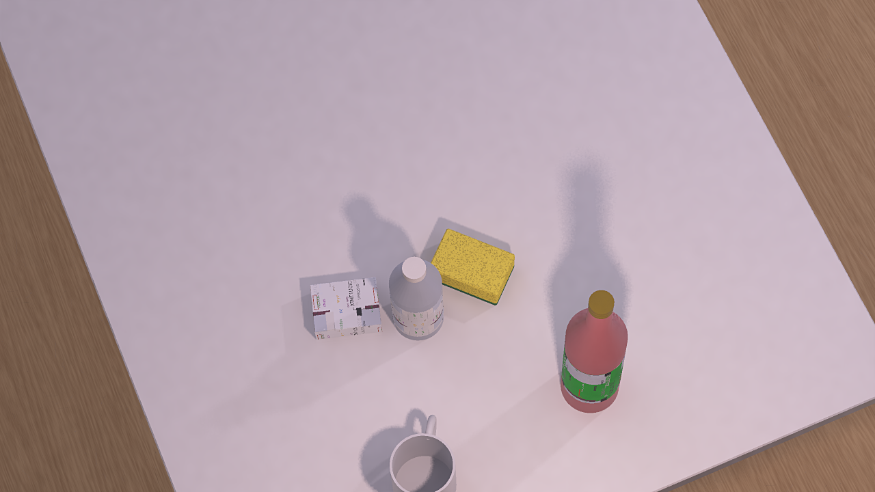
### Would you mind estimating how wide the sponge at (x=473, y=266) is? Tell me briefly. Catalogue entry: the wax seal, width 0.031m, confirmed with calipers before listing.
Measured across, the sponge at (x=473, y=266) comes to 0.07m.

